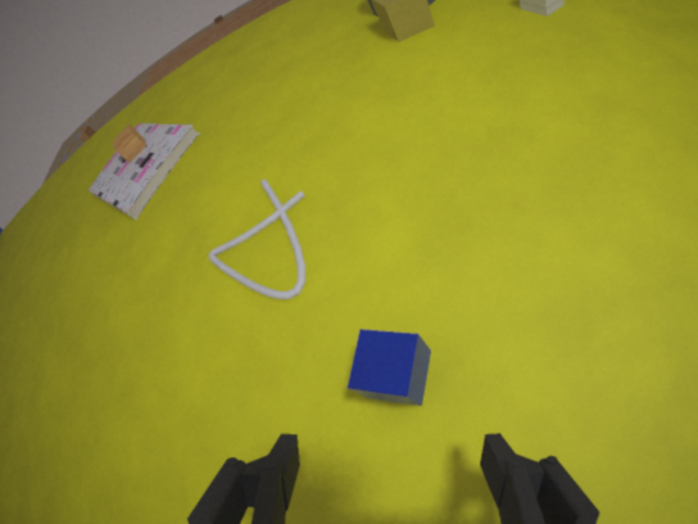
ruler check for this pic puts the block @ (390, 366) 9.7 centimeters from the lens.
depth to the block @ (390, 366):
9.7 centimeters.
